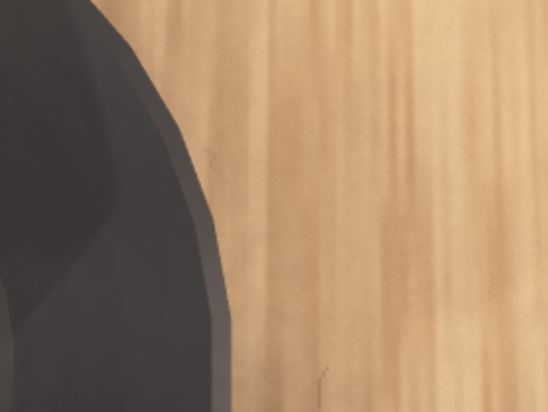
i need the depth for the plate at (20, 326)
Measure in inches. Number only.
6.6
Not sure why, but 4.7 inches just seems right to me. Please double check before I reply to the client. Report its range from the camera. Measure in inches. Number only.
6.6
